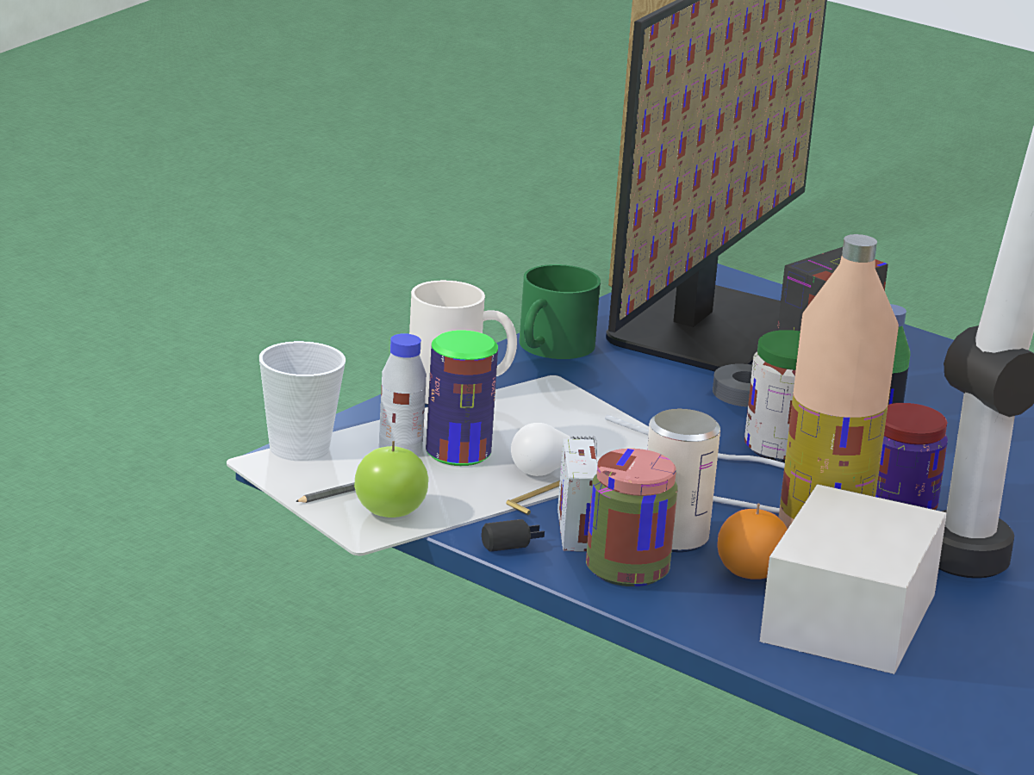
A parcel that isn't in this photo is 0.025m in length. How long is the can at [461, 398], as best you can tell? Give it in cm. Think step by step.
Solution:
Distance from the camera ≈ 250.1 cm
Edge pixels: (458, 465), (465, 330)
Size in pixels = sqrt((465 - 458)^2 + (465 - 330)^2) = 135 px
Focal length ≈ 2530 px
Real size = distance from the camera * size in pixels / focal length = 250.1 * 135 / 2530 = 13.3 cm
